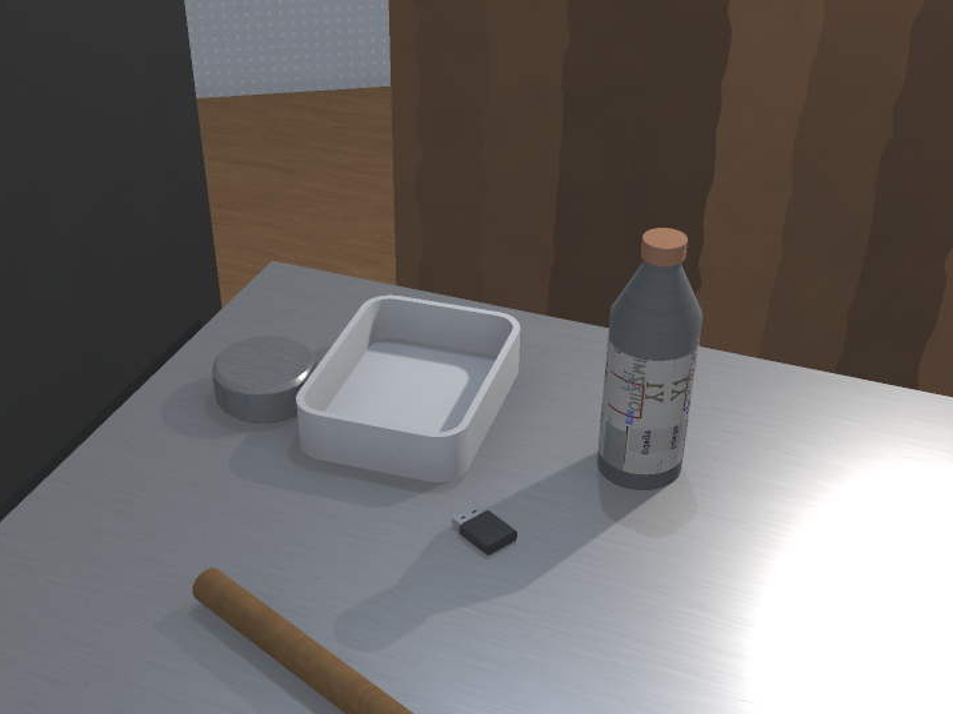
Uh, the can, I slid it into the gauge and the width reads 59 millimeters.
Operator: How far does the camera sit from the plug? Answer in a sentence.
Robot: The camera is 746 millimeters from the plug.
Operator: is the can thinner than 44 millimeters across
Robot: no
